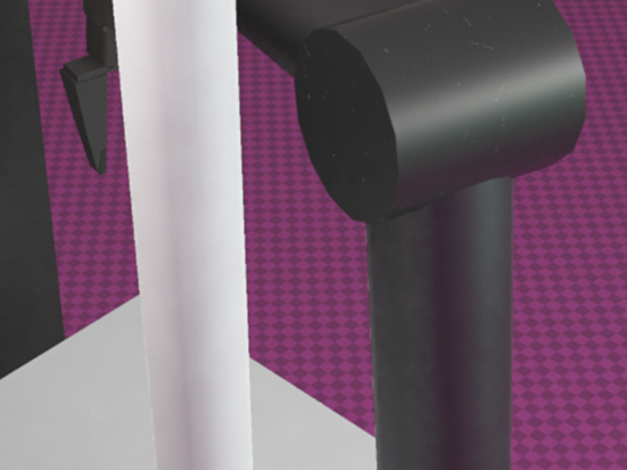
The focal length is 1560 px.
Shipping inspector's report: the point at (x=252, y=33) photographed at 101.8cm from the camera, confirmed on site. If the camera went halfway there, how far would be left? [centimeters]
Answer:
50.9cm
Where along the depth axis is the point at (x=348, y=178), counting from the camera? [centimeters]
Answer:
90.1cm
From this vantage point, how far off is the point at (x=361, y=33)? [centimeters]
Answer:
86cm
